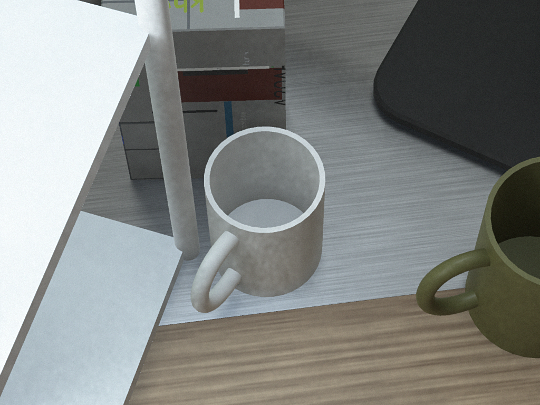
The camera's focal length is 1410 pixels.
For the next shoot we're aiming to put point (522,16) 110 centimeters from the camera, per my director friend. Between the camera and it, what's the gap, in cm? About 88.8 centimeters.
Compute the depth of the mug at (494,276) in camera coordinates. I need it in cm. About 73.7 centimeters.
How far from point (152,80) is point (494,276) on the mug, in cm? About 21.4 centimeters.
